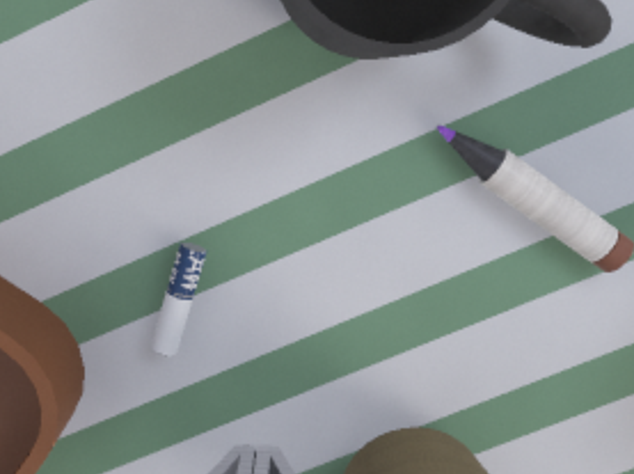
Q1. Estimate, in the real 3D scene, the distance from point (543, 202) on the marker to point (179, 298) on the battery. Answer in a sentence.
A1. The vector from point (543, 202) on the marker to point (179, 298) on the battery has a length of 13.9 centimeters.

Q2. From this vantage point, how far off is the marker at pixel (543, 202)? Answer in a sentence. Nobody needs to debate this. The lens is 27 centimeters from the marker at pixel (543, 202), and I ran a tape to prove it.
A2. The distance from the camera to the marker at pixel (543, 202) is 27 centimeters.

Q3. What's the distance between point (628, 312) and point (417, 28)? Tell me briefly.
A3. Straight-line distance, point (628, 312) to point (417, 28): 13.8 centimeters.

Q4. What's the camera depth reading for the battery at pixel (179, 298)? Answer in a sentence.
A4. The battery at pixel (179, 298) is at a depth of 27.7 centimeters.

